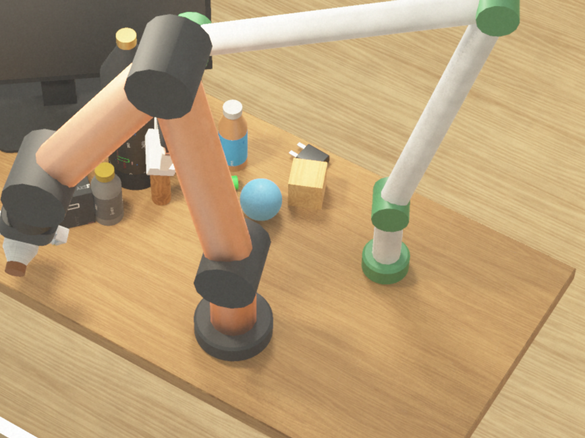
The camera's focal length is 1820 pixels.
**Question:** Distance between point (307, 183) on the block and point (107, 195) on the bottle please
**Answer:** about 0.31 m

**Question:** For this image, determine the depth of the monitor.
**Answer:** about 2.9 m

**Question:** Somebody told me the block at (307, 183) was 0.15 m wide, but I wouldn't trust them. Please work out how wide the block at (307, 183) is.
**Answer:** about 0.06 m

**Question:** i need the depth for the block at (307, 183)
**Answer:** about 2.86 m

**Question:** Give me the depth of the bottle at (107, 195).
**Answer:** about 2.81 m

